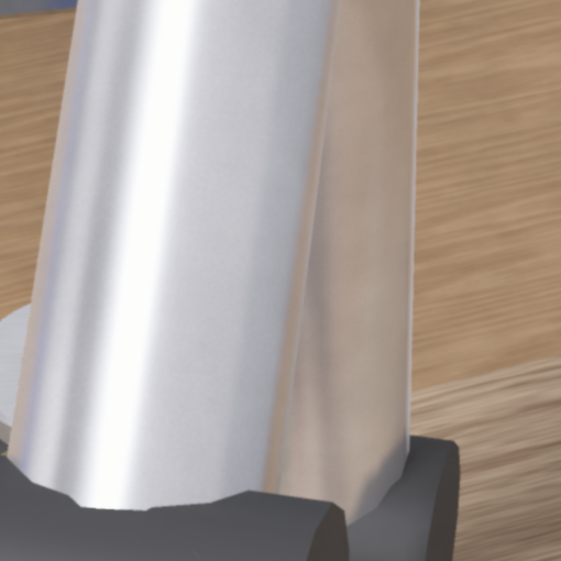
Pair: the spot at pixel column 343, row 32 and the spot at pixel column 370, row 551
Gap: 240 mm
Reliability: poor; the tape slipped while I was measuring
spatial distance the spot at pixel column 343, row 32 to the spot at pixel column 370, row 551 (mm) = 212
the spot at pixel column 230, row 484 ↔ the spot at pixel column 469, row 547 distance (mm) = 555
